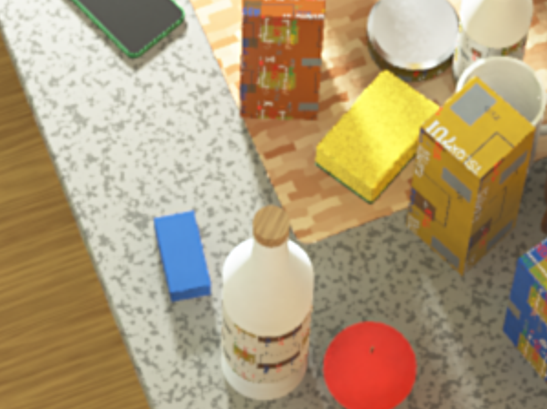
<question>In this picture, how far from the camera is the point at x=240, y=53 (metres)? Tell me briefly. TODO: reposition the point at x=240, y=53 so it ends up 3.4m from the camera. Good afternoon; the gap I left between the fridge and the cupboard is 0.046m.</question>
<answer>Approximately 3.05m.</answer>
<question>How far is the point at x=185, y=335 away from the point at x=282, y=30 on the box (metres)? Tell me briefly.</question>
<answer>They're about 0.29m apart.</answer>
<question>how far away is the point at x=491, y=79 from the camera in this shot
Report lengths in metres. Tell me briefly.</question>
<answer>Roughly 3.11m.</answer>
